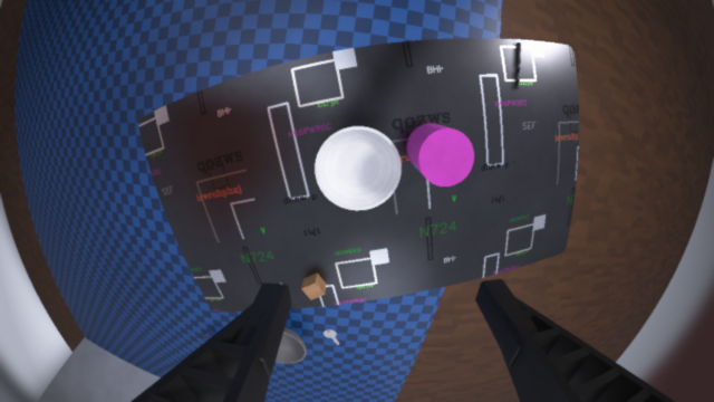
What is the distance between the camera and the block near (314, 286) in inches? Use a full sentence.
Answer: The z-distance from the camera to the block near (314, 286) is 13.1 inches.
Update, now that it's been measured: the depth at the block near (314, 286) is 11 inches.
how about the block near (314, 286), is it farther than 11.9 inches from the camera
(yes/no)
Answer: No
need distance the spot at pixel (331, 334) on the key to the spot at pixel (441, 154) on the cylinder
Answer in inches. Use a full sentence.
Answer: The straight-line distance between the spot at pixel (331, 334) on the key and the spot at pixel (441, 154) on the cylinder is 10.8 inches.
